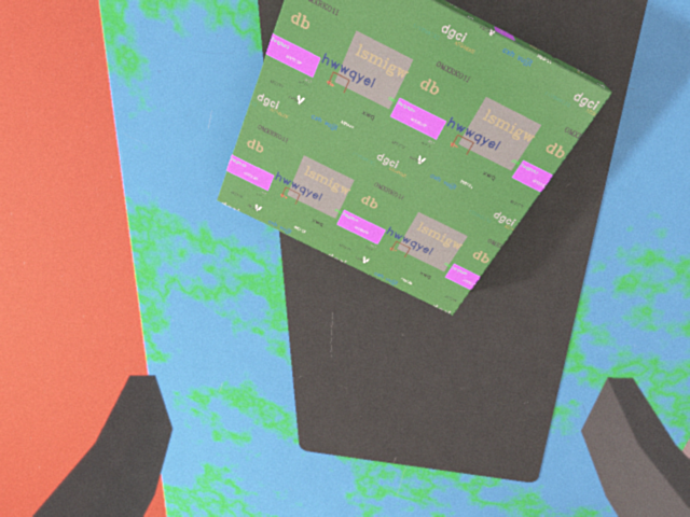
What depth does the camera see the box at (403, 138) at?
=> 37.8 centimetres.
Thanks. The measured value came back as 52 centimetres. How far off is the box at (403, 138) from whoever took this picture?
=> 52 centimetres.
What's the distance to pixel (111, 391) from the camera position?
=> 269.1 centimetres.
